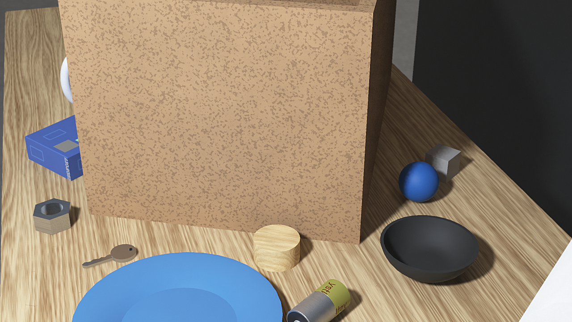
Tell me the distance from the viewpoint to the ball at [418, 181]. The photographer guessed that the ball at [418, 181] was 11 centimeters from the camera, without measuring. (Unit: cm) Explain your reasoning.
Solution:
Real size ~ 3.9 cm
Opposite edges: (398, 181), (439, 181)
Size in the image = 439 - 398 = 41 px
Focal length ~ 800 px
Depth = focal length * real size / size in the image = 800 * 3.9 / 41 = 76.1 cm
